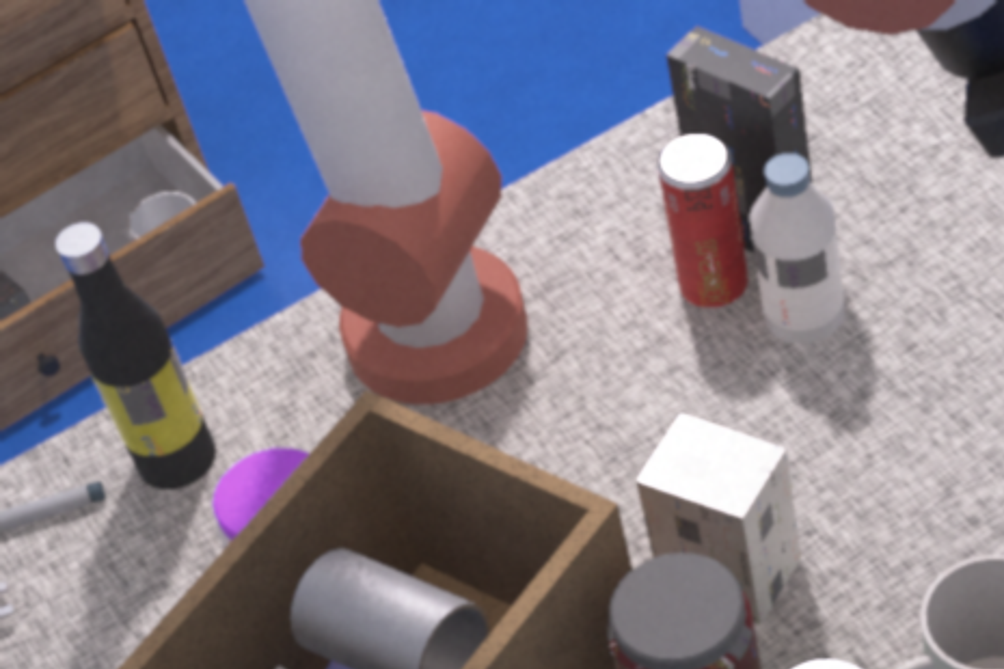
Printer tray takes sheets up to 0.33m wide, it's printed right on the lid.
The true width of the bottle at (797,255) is 0.06m.
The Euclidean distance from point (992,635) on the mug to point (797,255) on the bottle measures 0.32m.
